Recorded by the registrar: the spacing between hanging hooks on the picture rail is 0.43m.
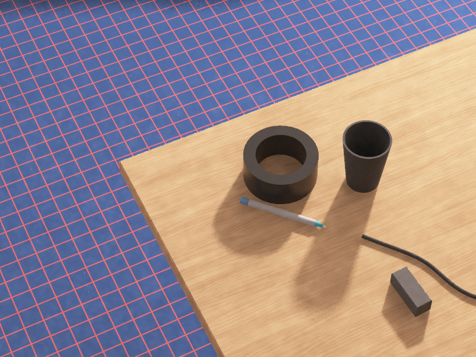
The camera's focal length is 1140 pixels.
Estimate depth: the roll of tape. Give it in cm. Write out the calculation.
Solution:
Real size ~ 11.0 cm
Endpoints: (243, 164), (317, 164)
Size in pixels = 317 - 243 = 74 px
Depth = focal length * real size / size in pixels = 1140 * 11.0 / 74 = 169.5 cm
